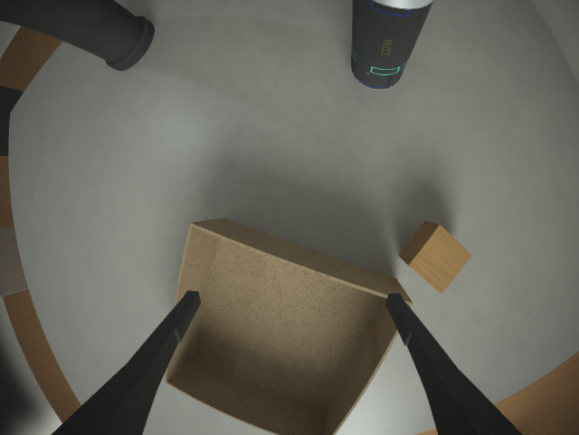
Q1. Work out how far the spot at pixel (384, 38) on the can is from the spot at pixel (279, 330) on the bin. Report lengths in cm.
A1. approx 28.3 centimetres

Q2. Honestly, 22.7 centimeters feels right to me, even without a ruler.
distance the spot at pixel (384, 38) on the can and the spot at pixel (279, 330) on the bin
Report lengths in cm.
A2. Close to 28.3 centimetres.

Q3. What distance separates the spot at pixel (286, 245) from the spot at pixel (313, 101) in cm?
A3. They're about 14.5 centimetres apart.

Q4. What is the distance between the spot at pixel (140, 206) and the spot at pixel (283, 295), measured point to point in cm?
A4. About 20.7 centimetres, straight-line.

